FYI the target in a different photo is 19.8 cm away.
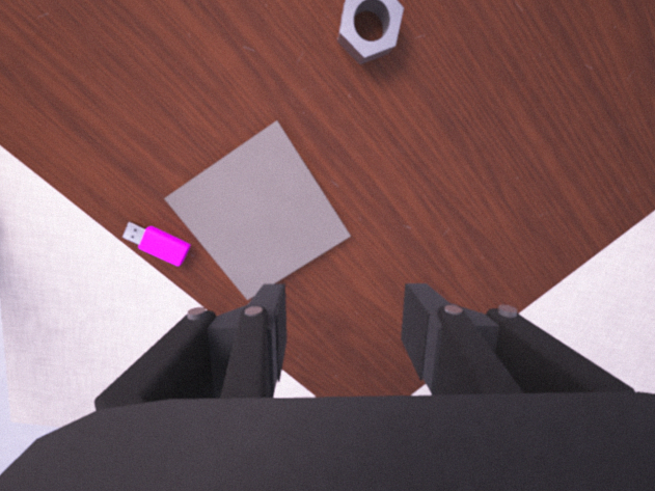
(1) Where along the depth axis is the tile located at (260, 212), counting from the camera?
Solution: About 21.3 cm from the camera.
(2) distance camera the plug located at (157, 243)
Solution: Approximately 21.1 cm.
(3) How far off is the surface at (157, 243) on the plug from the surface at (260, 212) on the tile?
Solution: It's about 7.3 cm.
